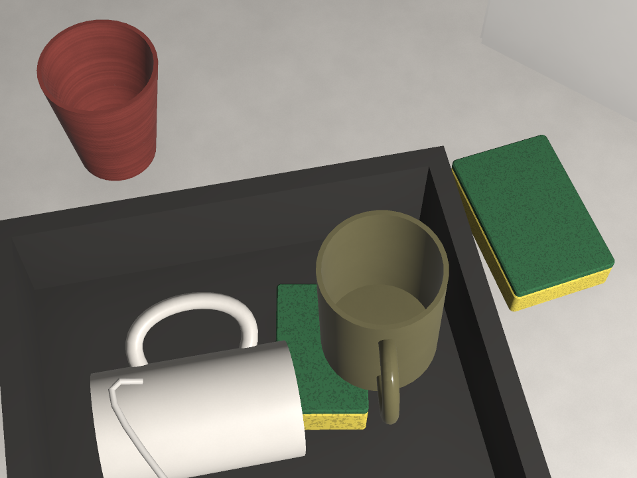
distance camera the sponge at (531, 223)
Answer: Approximately 77.1 centimetres.
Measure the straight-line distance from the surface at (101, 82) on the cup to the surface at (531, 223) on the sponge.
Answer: Approximately 32.2 centimetres.
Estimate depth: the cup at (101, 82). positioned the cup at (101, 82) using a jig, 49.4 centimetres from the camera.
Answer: 49.4 centimetres.
